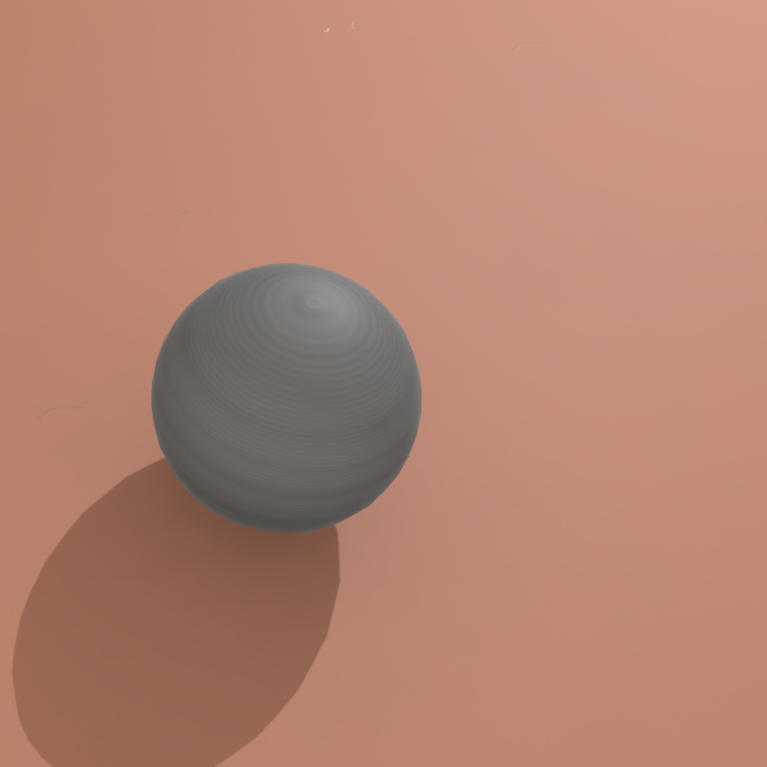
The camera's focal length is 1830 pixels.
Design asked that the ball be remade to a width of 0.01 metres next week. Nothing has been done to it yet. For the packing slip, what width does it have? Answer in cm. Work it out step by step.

Distance from the camera ≈ 28.1 cm
Edge pixels: (190, 493), (381, 302)
Size in the image = sqrt((381 - 190)^2 + (493 - 302)^2) = 270 px
Physical size = distance from the camera * size in the image / focal length = 28.1 * 270 / 1830 = 4.1 cm
